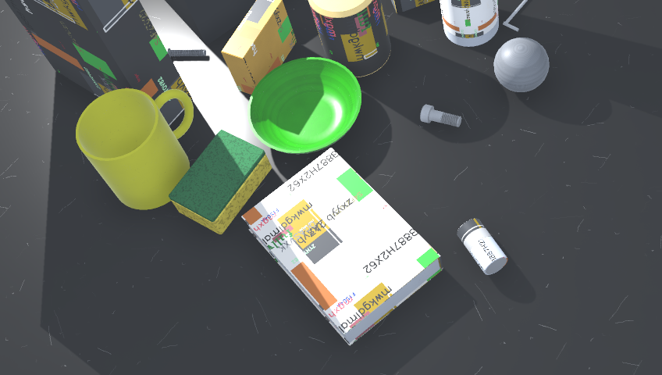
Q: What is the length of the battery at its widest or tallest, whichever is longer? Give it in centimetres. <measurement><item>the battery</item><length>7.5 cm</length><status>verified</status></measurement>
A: 7.5 cm, as you mentioned.
